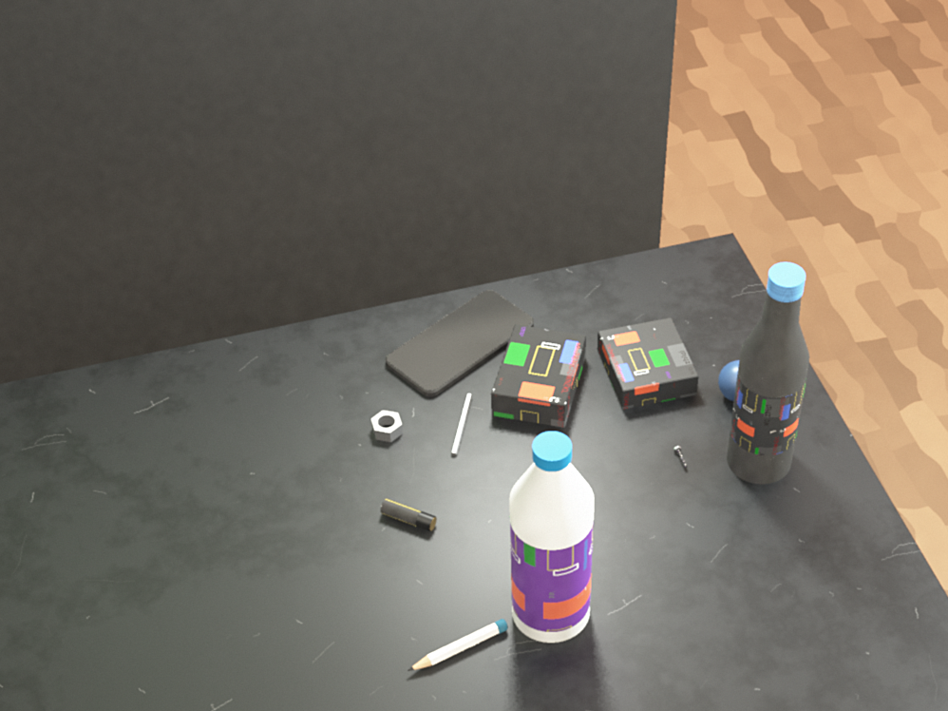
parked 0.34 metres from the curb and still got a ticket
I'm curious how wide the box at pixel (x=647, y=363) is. about 0.08 metres
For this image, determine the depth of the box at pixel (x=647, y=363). about 1.54 metres
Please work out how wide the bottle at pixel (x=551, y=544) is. about 0.06 metres
